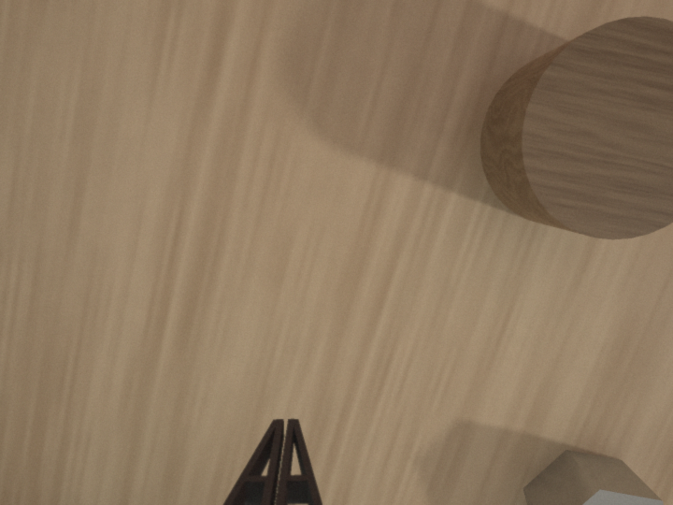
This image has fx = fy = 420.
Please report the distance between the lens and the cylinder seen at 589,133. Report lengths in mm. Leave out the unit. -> 107
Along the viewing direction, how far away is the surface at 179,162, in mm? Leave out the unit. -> 136
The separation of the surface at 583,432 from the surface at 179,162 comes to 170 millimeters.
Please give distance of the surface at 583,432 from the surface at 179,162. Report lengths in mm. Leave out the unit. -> 170
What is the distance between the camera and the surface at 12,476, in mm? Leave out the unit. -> 153
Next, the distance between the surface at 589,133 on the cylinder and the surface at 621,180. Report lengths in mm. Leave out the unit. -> 15
